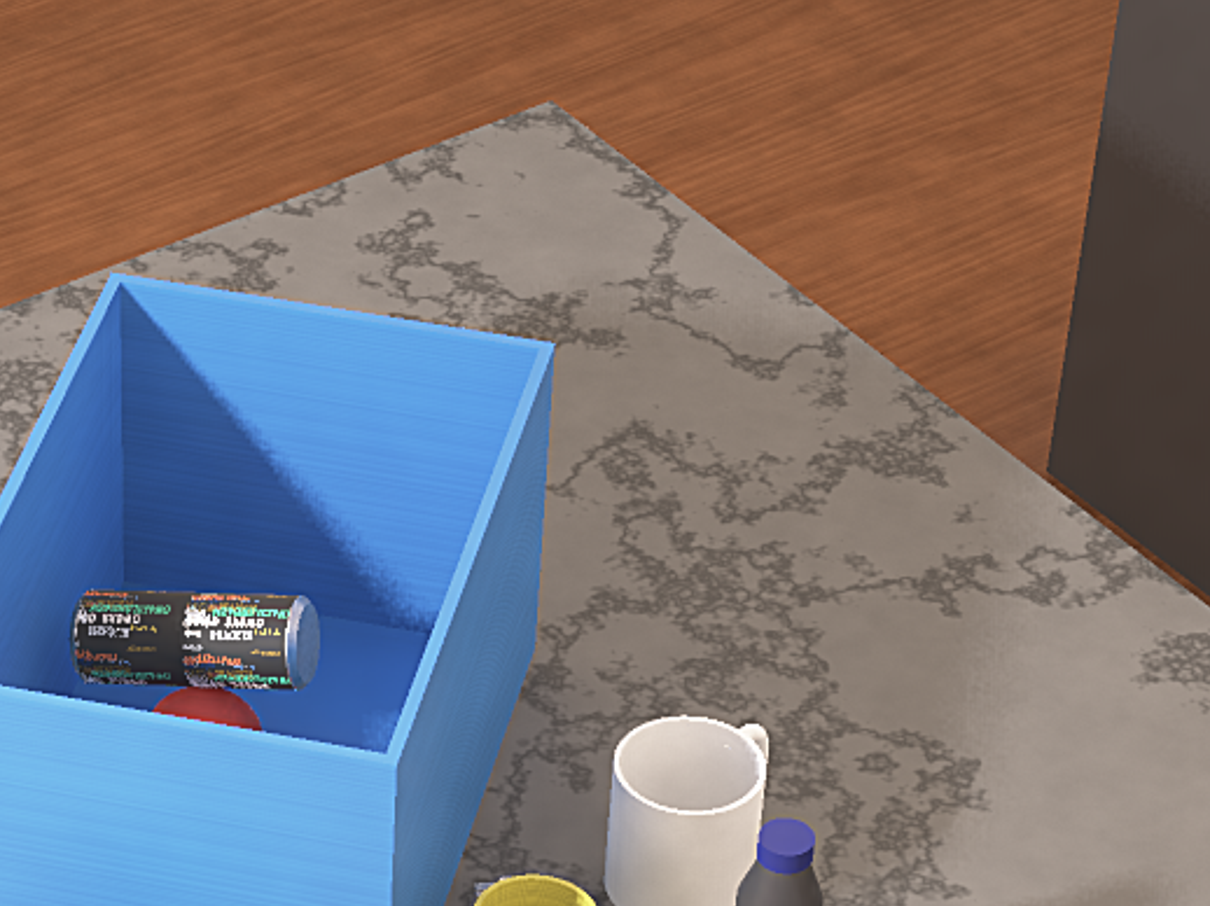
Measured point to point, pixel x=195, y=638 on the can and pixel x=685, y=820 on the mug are 29 cm apart.
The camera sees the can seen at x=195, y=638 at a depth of 270 cm.
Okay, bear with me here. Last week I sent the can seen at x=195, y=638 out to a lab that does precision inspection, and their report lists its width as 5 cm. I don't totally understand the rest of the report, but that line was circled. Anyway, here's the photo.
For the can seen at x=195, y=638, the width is 5 cm.
